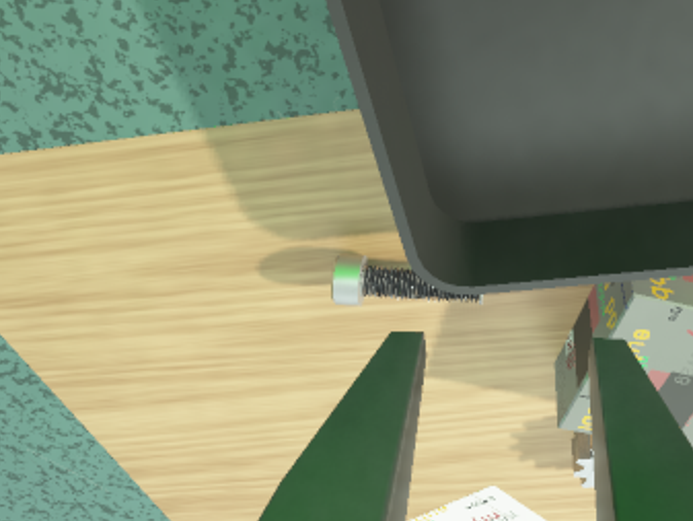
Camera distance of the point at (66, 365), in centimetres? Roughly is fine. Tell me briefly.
The camera is separated from the point at (66, 365) by 33 cm.

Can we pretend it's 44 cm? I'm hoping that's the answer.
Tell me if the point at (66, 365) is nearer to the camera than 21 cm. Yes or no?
No

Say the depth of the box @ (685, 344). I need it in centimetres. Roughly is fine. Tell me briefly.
The distance from the camera to the box @ (685, 344) is 20 cm.

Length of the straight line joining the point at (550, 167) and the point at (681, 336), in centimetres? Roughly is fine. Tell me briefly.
Going straight from the point at (550, 167) to the point at (681, 336) covers 7 cm.

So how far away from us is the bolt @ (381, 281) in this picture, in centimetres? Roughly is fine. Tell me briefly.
The bolt @ (381, 281) sits 24 cm from the camera.

